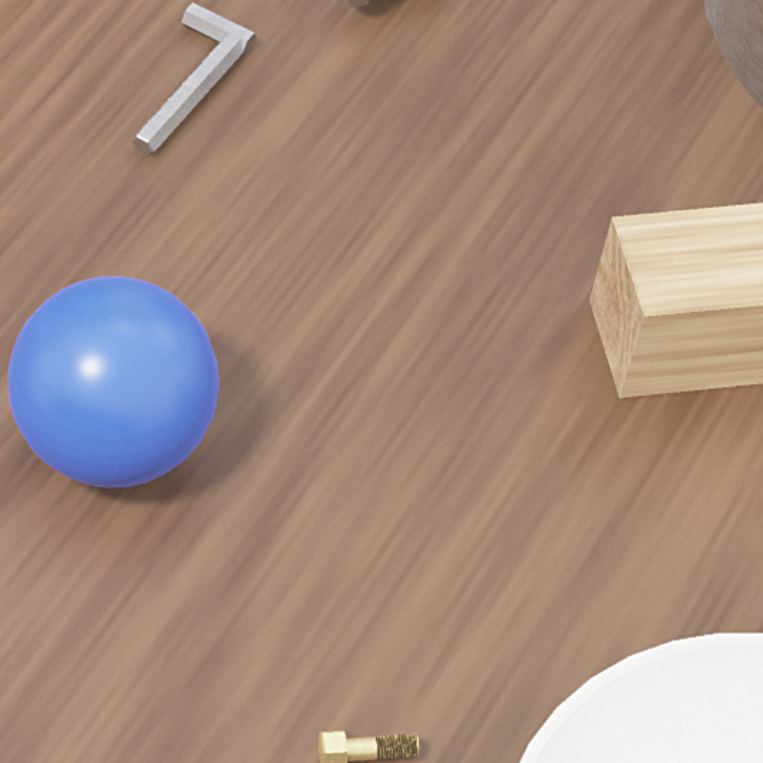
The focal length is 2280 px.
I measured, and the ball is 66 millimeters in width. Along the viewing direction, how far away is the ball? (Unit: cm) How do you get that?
Actual size = 6.6 cm (as stated)
Edge pixels: (39, 456), (187, 308)
Size in pixels = √((187 − 39)² + (456 − 308)²) = 209 px
Depth = focal length × actual size ÷ size in pixels = 2280 × 6.6 ÷ 209 = 72.0 cm
